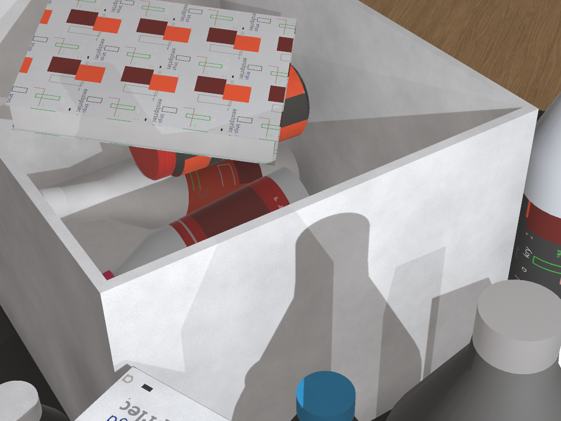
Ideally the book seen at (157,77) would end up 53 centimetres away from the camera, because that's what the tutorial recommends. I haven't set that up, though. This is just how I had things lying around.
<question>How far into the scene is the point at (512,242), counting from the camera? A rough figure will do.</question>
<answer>Around 65 centimetres.</answer>
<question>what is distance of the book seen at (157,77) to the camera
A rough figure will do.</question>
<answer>Roughly 69 centimetres.</answer>
